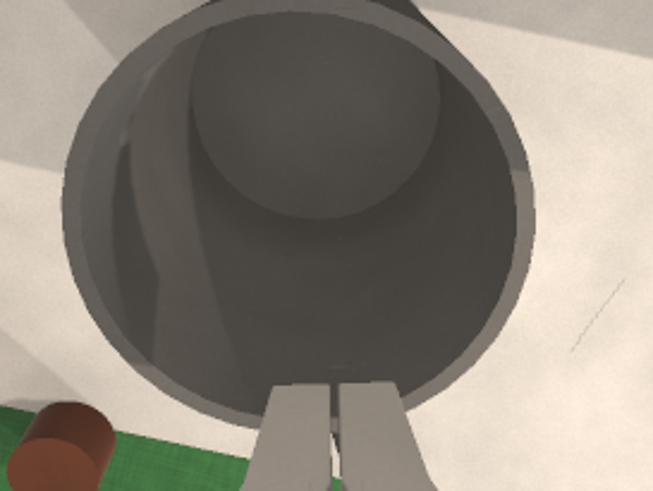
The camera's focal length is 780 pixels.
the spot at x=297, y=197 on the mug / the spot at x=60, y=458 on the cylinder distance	0.111 m
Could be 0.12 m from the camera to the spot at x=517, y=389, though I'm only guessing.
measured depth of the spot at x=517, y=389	0.259 m
